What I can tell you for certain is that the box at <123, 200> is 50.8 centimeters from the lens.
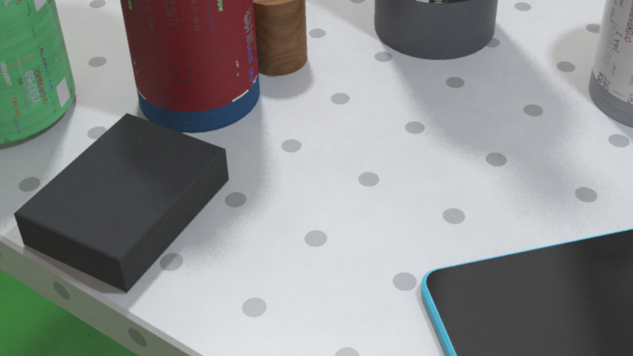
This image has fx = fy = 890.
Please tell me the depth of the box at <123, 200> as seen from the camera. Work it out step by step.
Distance from the camera: about 50.8 cm (your figure)
No estimate is needed, so the answer is 50.8 cm.
